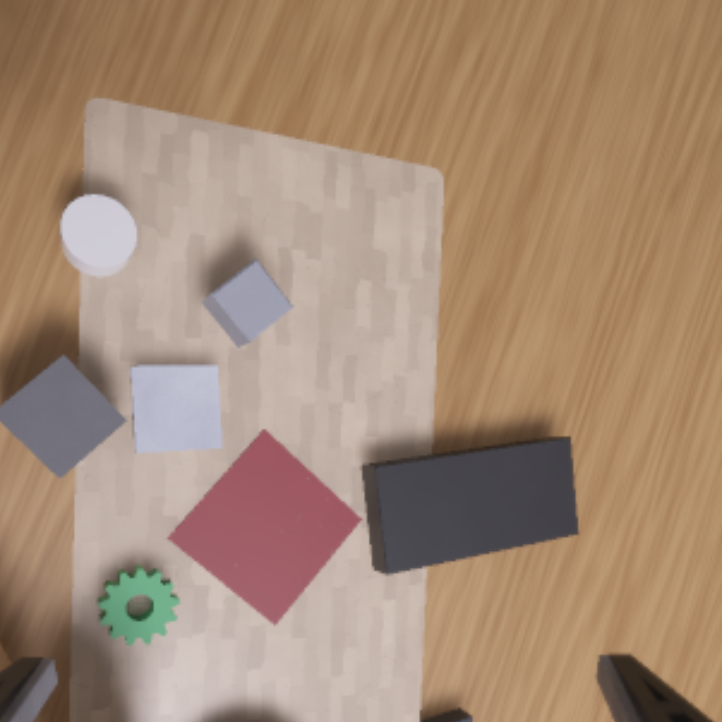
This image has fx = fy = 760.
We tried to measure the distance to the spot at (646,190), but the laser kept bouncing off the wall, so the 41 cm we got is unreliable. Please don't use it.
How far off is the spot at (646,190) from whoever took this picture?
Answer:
56.2 cm.
